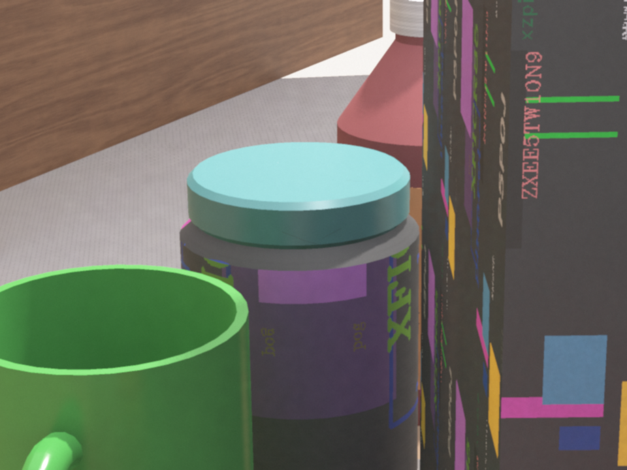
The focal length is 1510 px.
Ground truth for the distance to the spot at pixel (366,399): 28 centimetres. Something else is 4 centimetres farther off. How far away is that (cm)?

32 centimetres

